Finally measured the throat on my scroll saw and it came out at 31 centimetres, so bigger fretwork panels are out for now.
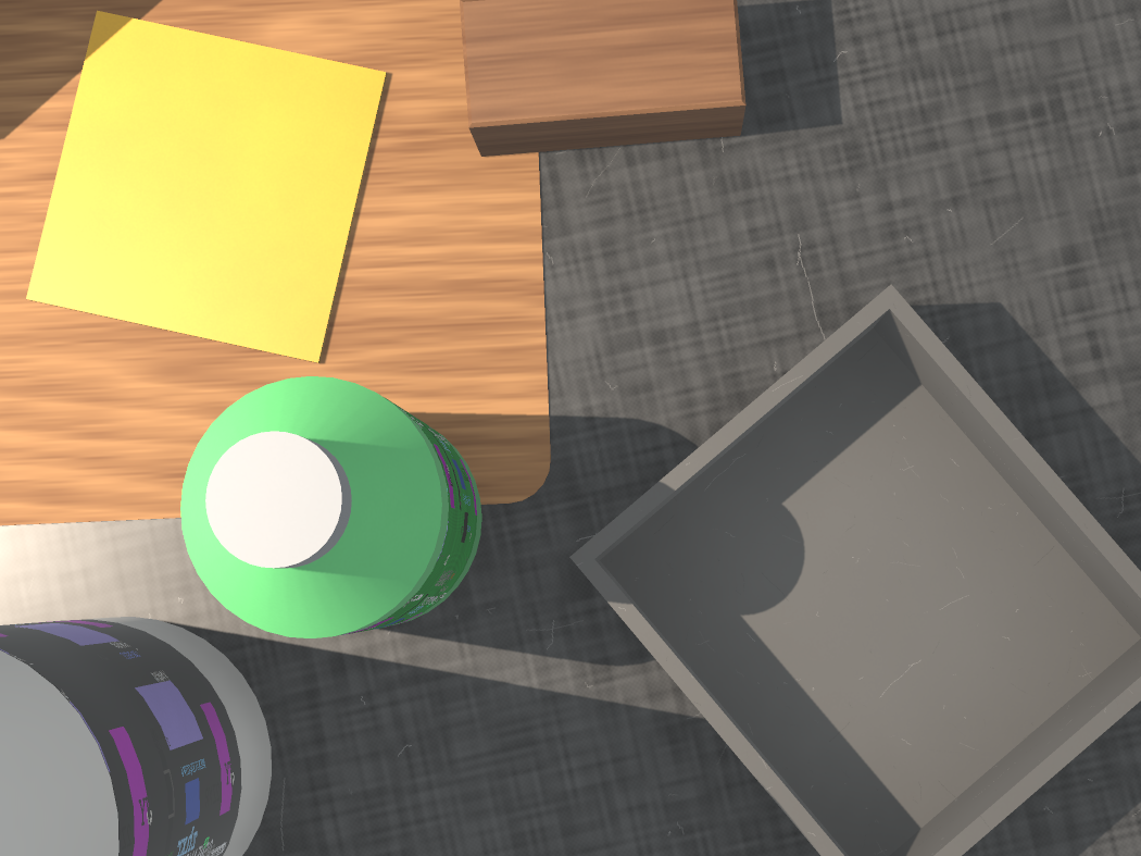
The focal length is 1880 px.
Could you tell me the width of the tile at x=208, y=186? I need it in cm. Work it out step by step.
Depth ~ 56.1 cm
Edge pixels: (61, 154), (353, 218)
Size in pixels = sqrt((353 - 61)**2 + (218 - 154)**2) = 299 px
Actual size = depth * size in pixels / focal length = 56.1 * 299 / 1880 = 8.9 cm
